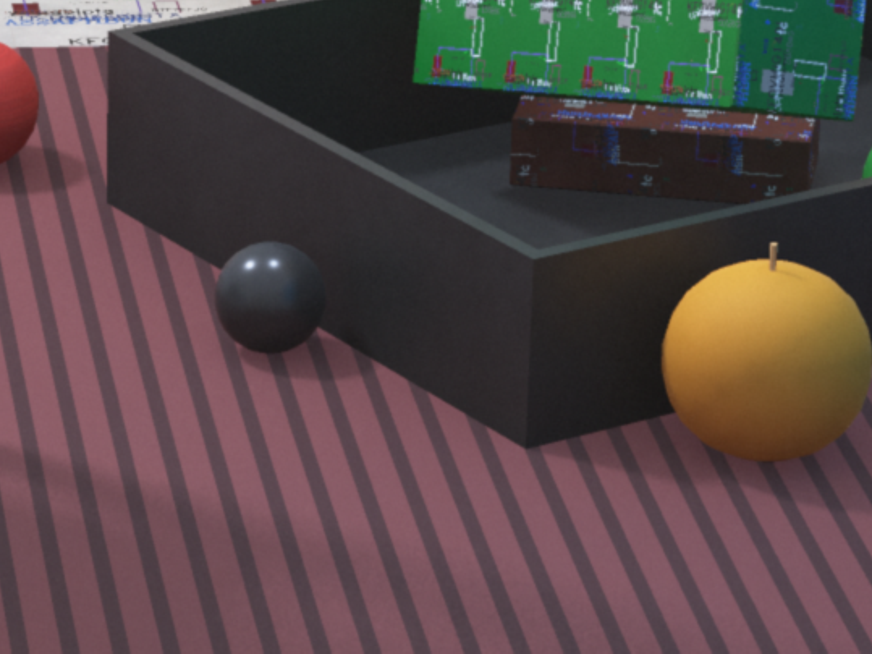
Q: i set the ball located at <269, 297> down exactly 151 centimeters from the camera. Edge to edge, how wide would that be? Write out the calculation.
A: Distance ≈ 151.0 cm (your figure)
Opposite edges: (231, 336), (307, 260)
Size in the image = √((307 - 231)² + (336 - 260)²) = 107 px
Focal length ≈ 4930 px
True size = distance · size in the image / focal length = 151.0 · 107 / 4930 = 3.3 cm
